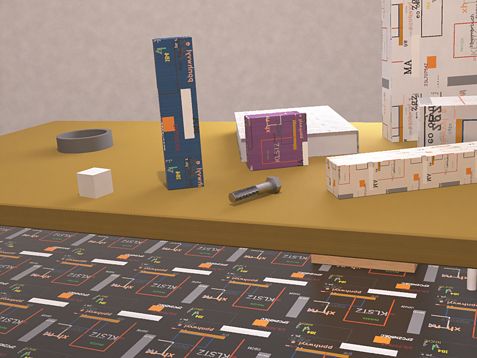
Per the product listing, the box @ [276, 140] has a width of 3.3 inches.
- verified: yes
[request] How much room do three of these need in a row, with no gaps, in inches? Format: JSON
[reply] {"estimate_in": 9.9}
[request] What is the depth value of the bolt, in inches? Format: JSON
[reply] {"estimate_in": 28.3}
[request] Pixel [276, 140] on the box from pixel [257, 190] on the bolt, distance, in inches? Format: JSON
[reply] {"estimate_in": 5.8}
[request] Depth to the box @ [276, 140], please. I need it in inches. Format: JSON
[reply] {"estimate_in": 33.3}
